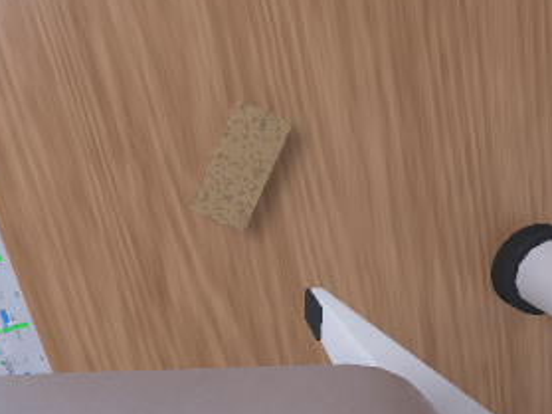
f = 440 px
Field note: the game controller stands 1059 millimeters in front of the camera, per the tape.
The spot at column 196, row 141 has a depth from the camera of 379 millimeters.
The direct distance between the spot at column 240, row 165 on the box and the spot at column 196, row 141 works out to 45 millimeters.
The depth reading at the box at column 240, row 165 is 371 millimeters.
